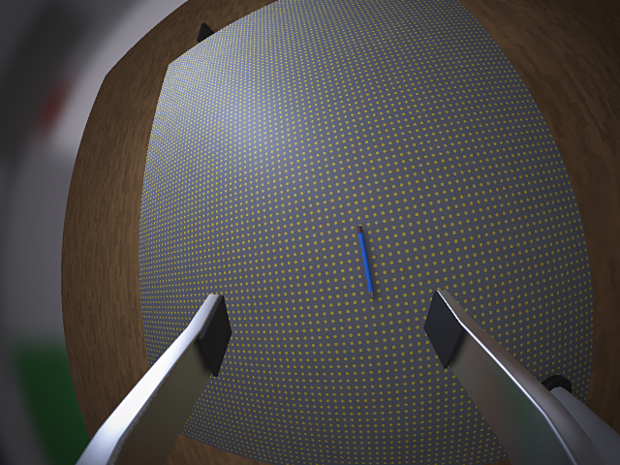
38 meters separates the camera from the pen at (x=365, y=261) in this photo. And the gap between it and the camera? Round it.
It looks closer to 0.41 meters, so I'd double-check that 38 meters.
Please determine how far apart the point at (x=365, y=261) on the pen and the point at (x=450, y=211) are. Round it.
0.17 meters
